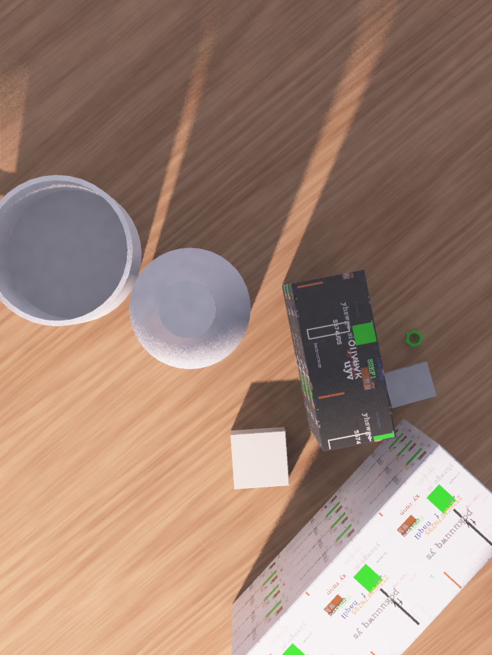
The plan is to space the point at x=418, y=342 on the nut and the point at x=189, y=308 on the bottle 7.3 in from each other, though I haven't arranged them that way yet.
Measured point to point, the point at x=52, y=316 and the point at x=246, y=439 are 5.5 in apart.
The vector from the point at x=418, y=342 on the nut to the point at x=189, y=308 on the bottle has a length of 9.5 in.
